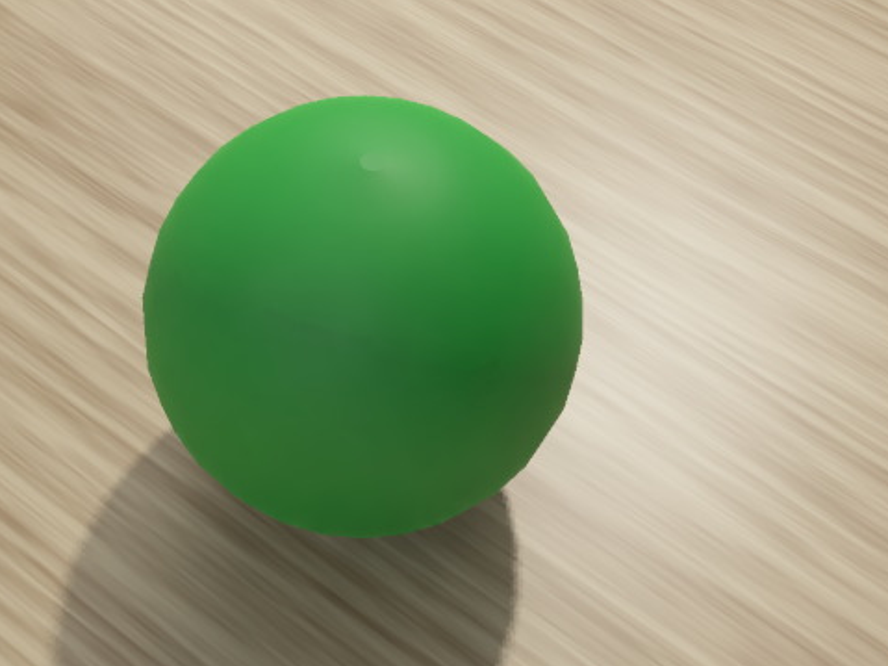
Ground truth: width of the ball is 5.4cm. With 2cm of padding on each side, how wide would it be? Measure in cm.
9.4cm.
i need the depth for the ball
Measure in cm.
21cm.
